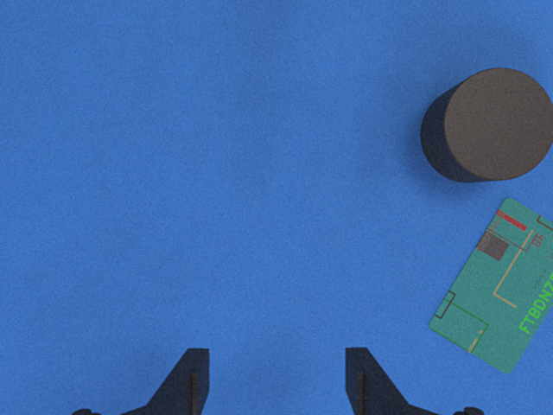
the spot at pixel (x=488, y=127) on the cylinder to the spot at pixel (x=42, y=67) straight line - 23.7 cm.
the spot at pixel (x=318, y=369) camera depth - 23.1 cm.
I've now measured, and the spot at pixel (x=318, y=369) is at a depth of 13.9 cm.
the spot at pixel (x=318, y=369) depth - 13.9 cm.
